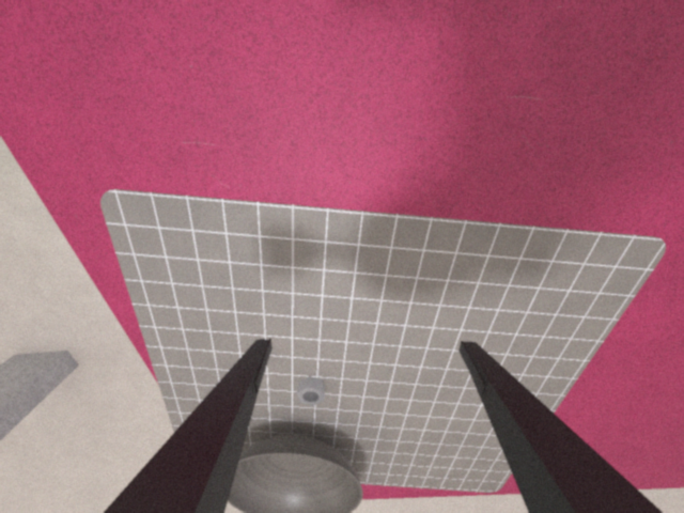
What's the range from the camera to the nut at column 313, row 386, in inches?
Looks like 11.3 inches.
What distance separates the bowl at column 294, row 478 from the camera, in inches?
Close to 15 inches.
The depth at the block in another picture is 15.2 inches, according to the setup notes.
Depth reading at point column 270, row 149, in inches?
I'd say 7.6 inches.
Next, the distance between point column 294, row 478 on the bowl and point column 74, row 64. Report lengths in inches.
Somewhere around 18.6 inches.
